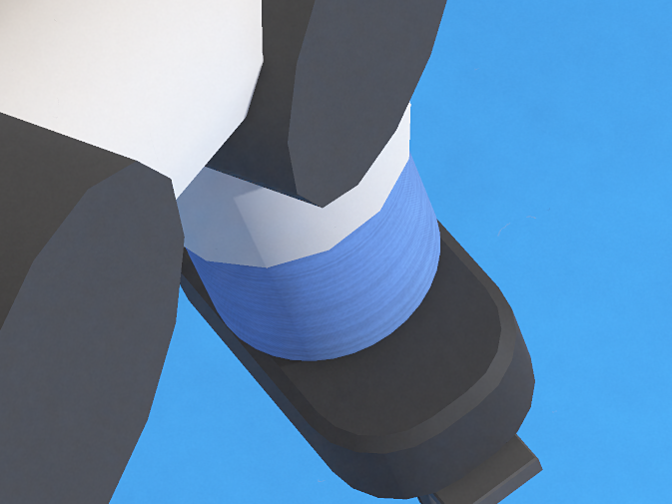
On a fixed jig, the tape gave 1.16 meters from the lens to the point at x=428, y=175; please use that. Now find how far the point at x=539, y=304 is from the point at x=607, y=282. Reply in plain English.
Straight line: 0.019 meters.

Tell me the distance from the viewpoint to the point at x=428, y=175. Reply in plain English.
1.16 meters.

